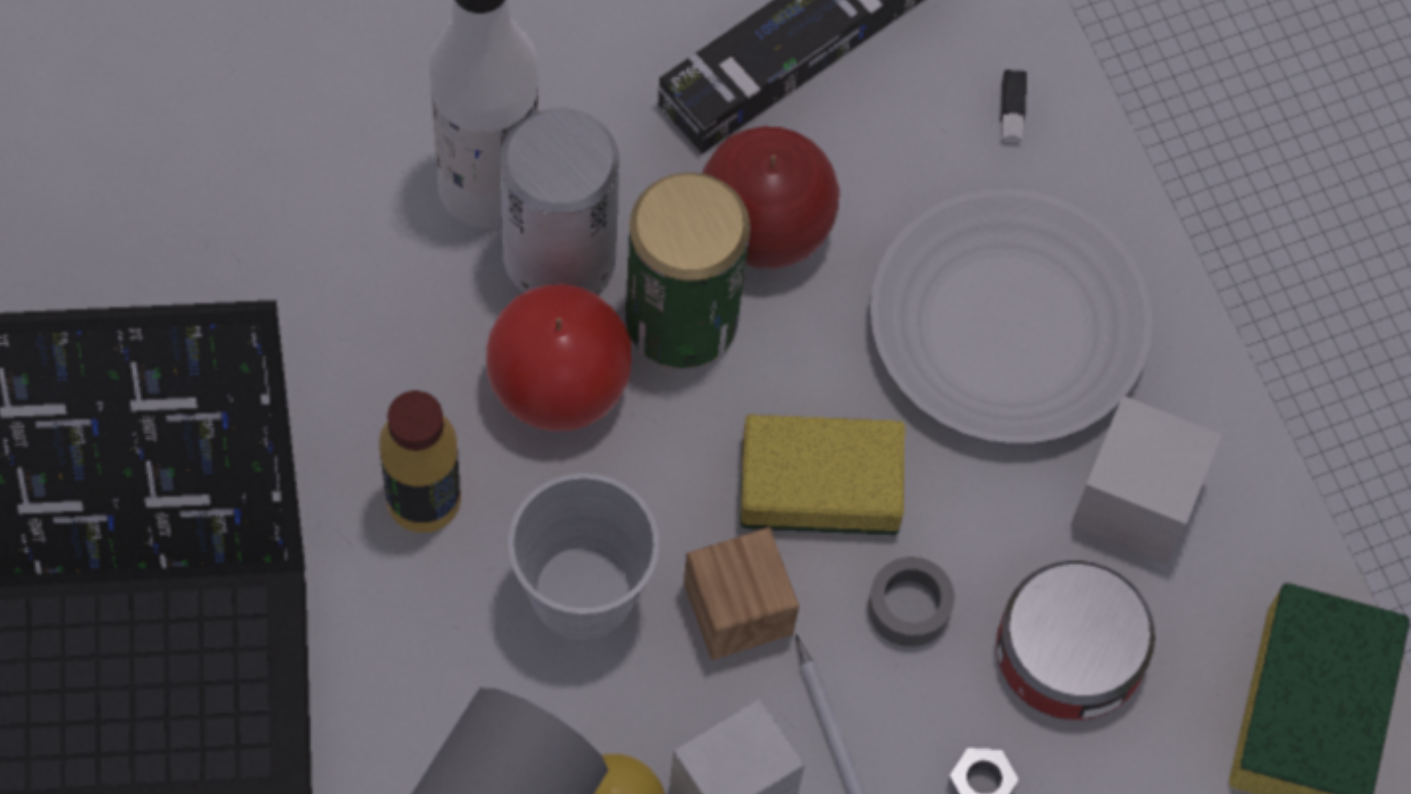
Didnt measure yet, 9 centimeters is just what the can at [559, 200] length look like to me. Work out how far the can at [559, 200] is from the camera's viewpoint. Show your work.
True span ≈ 10.5 cm
Opposite edges: (560, 107), (560, 284)
Apparent span = 284 − 107 = 177 px
Focal length ≈ 3140 px
Depth = focal length × true span / apparent span = 3140 × 10.5 / 177 = 186.3 cm
